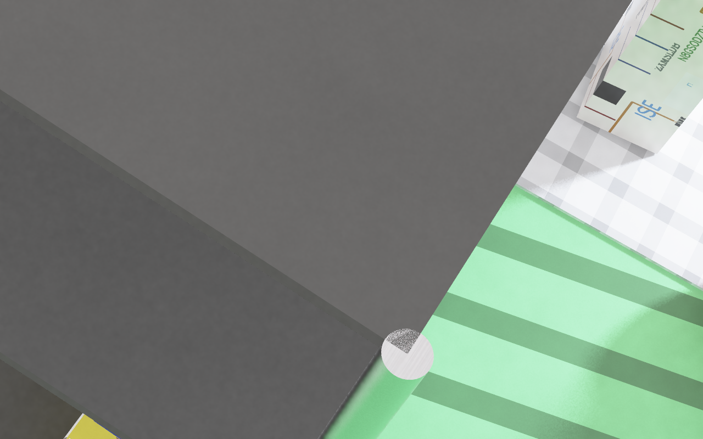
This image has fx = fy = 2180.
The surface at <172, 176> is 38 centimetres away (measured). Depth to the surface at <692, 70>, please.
77.8 centimetres

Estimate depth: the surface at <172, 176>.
38 centimetres

